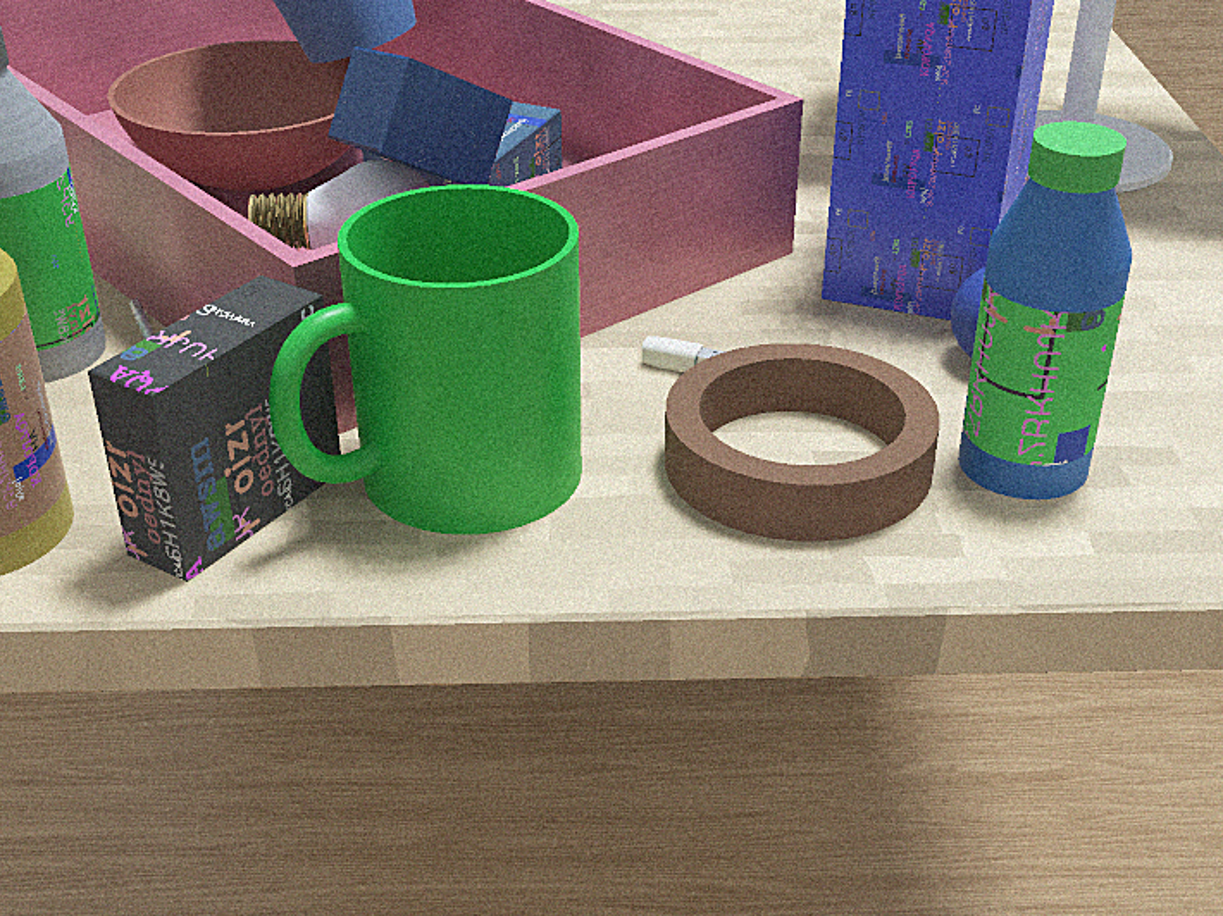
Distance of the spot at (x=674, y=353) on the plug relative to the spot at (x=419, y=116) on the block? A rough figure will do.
approximately 0.15 metres
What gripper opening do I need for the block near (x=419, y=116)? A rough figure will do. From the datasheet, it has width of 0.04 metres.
0.04 metres
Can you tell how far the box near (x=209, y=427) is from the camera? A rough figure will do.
approximately 0.51 metres
